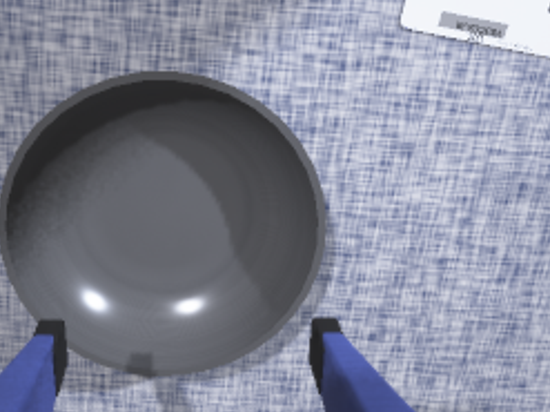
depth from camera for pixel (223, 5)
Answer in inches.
9.2 in

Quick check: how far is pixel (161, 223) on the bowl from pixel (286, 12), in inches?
3.7 in

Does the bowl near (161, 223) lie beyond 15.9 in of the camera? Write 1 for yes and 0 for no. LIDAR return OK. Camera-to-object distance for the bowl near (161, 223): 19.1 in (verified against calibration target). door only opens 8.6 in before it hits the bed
1

